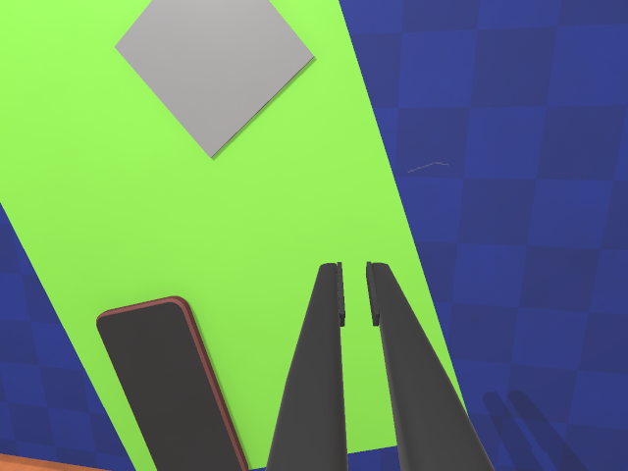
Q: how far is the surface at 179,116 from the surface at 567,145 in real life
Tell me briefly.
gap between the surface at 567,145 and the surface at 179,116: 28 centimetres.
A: Straight line: 28 centimetres.
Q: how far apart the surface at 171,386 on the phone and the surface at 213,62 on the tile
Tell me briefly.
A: It comes to 28 centimetres.
